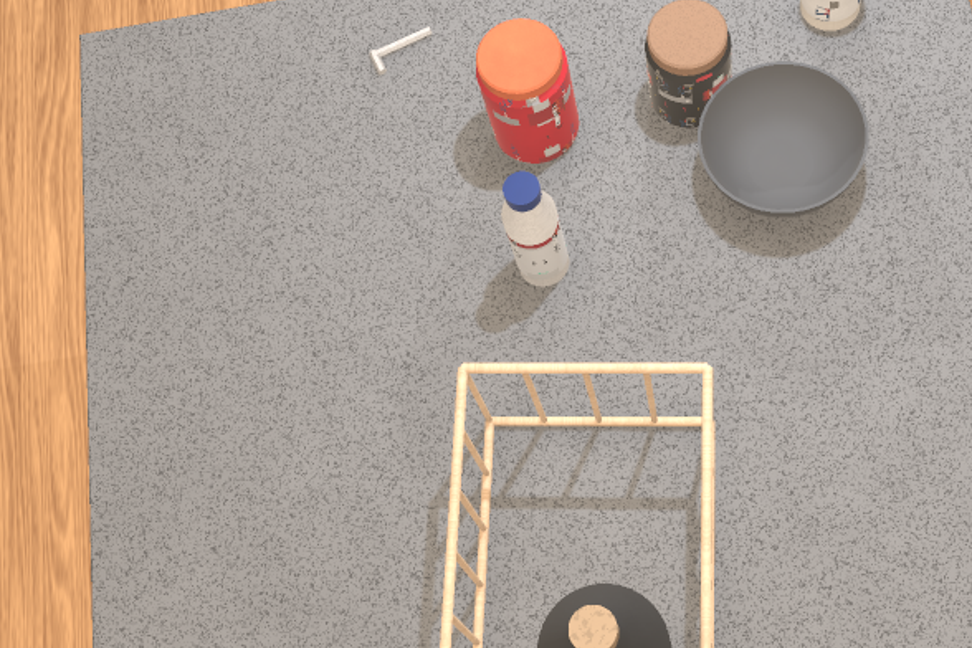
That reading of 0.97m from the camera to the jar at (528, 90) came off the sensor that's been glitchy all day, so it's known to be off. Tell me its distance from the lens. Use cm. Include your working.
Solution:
Actual size ≈ 7.4 cm
Edge pixels: (485, 103), (569, 79)
Apparent size = √((569 − 485)² + (103 − 79)²) = 87 px
Focal length ≈ 1460 px
Depth = focal length × actual size ÷ apparent size = 1460 × 7.4 ÷ 87 = 124.2 cm
